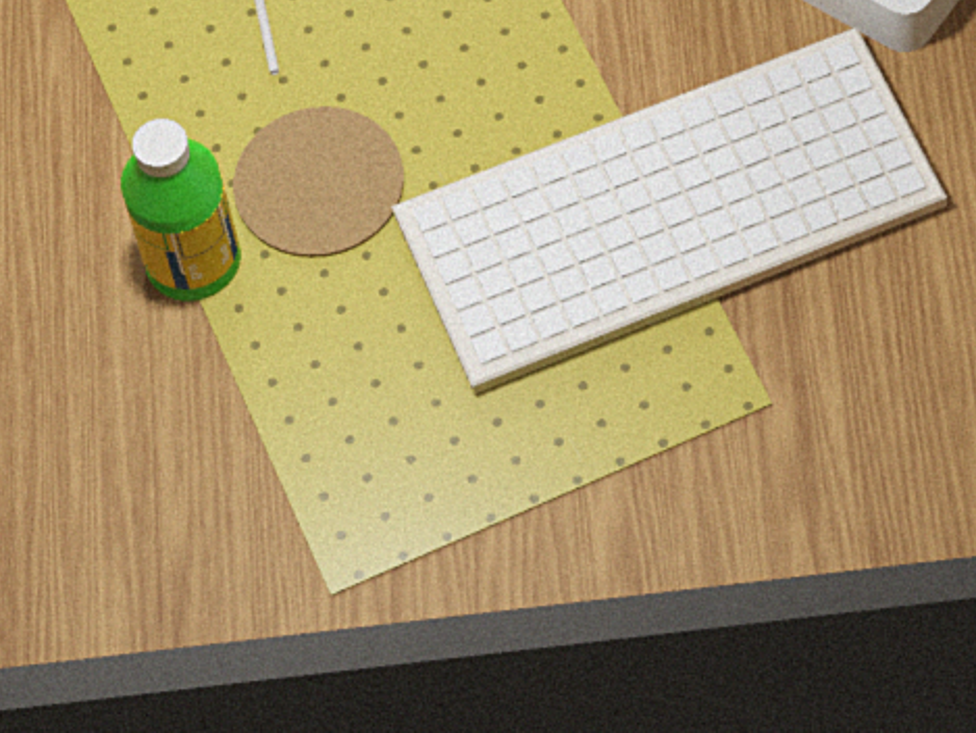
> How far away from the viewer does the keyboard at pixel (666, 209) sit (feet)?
8.1
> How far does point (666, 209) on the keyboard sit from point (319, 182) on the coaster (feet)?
0.7
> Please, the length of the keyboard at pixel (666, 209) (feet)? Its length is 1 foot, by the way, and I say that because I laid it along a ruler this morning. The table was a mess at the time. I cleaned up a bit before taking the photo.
1
